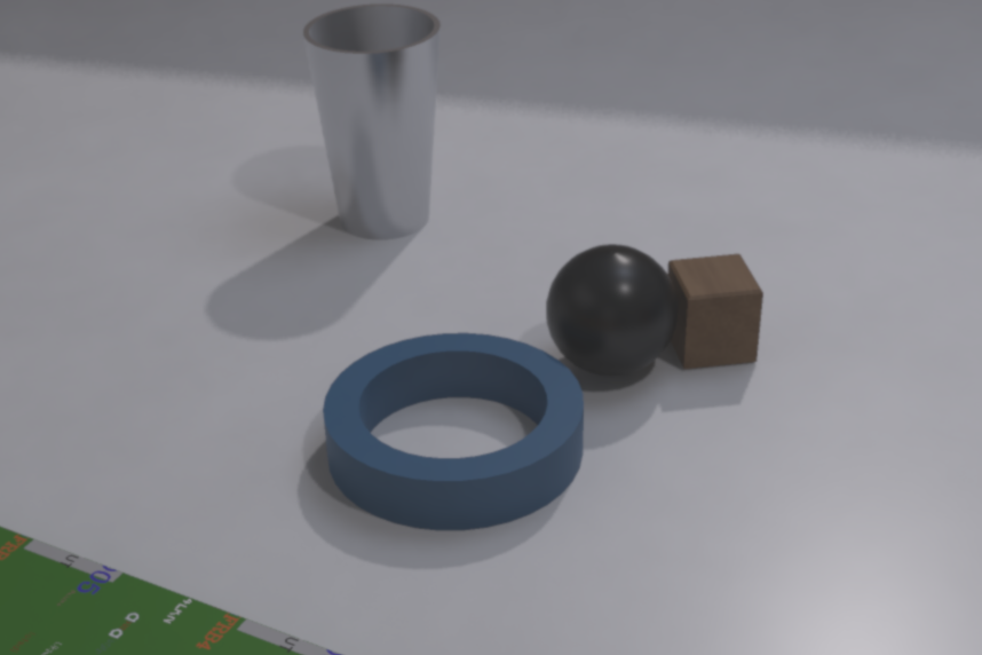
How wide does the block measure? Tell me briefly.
3.6 centimeters

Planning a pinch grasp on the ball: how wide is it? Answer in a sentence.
My estimate is 5.5 centimeters.

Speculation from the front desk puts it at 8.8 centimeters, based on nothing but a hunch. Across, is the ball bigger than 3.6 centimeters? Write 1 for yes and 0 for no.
1

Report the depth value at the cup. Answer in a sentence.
It's about 71.6 centimeters away.

